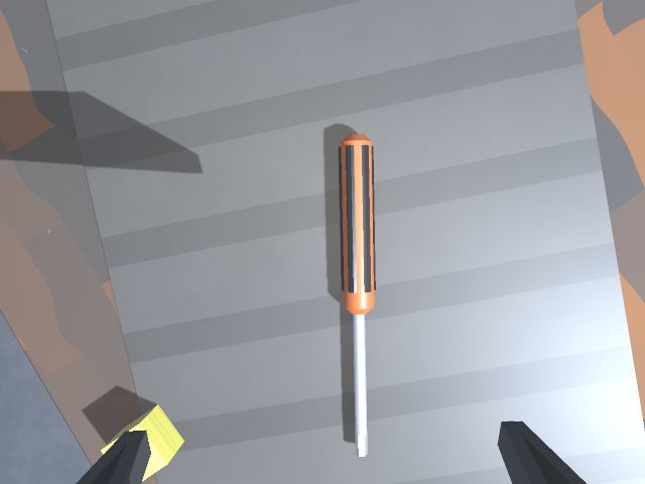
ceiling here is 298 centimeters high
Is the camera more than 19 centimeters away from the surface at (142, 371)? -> yes
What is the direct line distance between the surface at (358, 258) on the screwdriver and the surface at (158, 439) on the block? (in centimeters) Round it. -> 12 centimeters
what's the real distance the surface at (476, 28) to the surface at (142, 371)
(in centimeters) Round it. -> 21 centimeters
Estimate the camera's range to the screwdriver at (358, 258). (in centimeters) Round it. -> 22 centimeters
